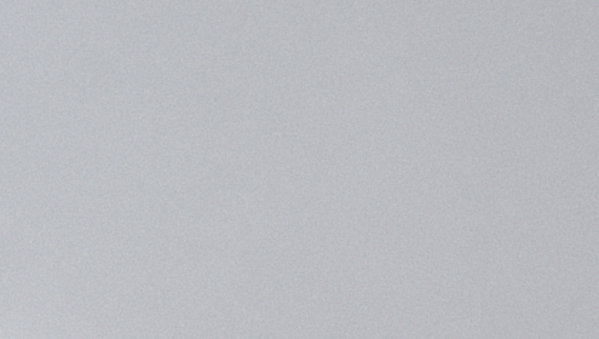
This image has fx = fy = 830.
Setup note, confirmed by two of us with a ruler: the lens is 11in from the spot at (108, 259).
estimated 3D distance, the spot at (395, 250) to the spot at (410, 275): 0.4in
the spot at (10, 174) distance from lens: 11.7in
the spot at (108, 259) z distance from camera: 11in
